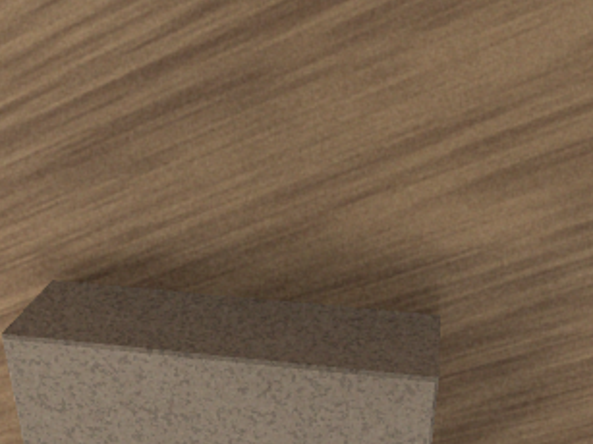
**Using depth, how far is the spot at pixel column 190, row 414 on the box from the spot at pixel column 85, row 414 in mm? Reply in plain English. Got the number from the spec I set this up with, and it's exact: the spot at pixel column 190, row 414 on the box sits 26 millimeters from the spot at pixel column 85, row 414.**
It's 26 millimeters.

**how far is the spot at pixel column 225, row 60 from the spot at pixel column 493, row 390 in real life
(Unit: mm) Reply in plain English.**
I get 105 millimeters.

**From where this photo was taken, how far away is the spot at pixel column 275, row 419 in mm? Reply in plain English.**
The camera is 174 millimeters from the spot at pixel column 275, row 419.

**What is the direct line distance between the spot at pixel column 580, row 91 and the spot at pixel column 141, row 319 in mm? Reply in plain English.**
It comes to 111 millimeters.

